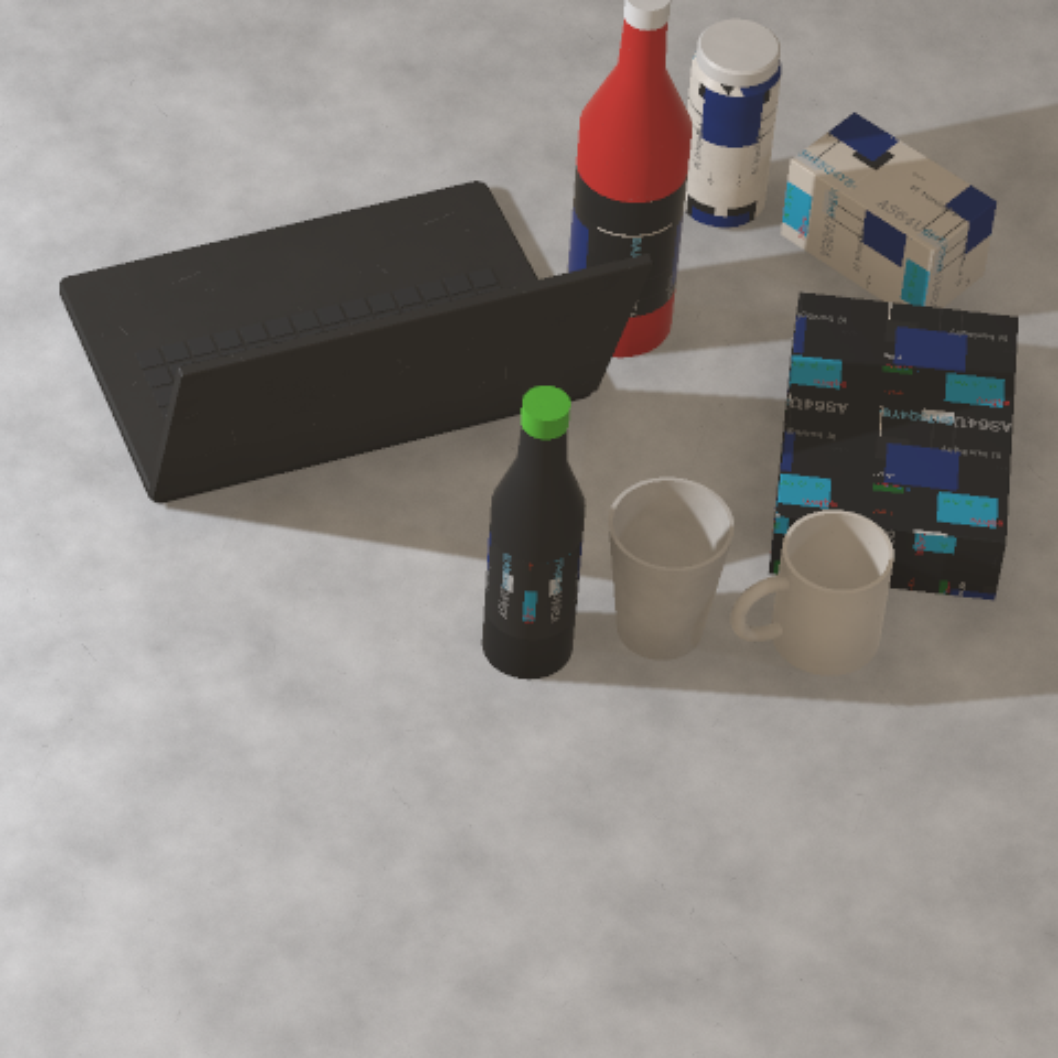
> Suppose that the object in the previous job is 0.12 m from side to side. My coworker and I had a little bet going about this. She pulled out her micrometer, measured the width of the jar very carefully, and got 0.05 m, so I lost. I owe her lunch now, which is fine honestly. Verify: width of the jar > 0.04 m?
yep
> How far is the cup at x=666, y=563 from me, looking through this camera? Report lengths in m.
2.55 m
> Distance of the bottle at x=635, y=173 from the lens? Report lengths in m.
2.58 m
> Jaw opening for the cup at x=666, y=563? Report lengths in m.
0.06 m
